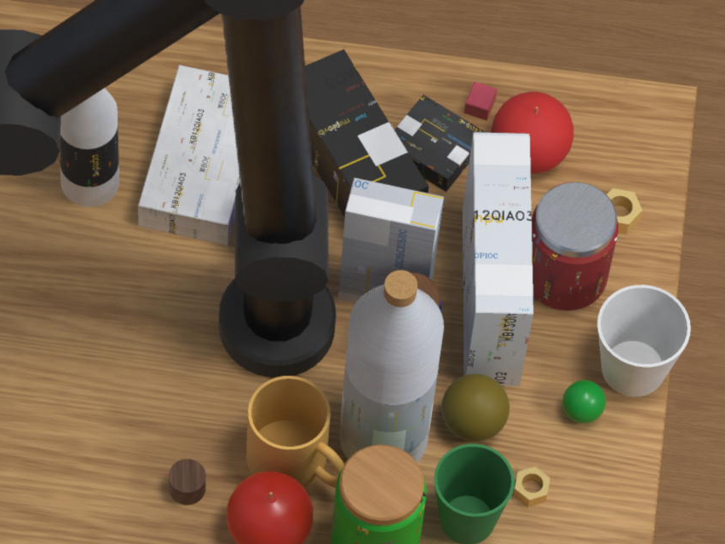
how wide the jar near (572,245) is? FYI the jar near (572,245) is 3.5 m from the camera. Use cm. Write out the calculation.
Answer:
Depth ≈ 350.0 cm, as given
Opposite edges: (532, 245), (614, 245)
Span in pixels = 614 - 532 = 82 px
Focal length ≈ 3570 px
True span = depth · span in pixels / focal length = 350.0 · 82 / 3570 = 8.0 cm
